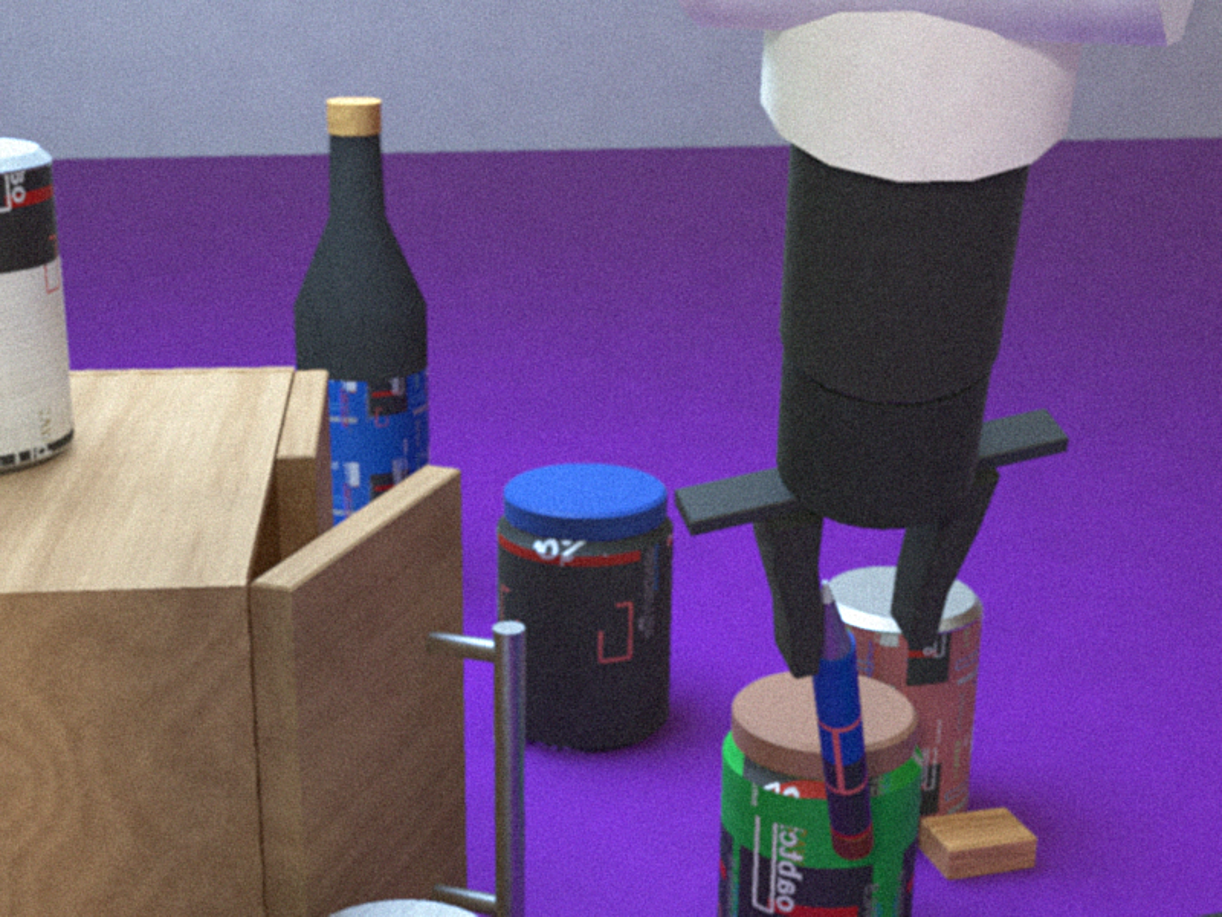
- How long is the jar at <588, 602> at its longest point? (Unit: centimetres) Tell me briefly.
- Estimated 14.7 cm.
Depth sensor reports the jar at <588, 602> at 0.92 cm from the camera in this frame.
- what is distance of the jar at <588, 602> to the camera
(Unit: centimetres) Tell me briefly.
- About 84.6 cm, going by the photo. Is 0.92 cm a typo?
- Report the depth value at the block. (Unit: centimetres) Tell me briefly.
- About 76.4 cm.
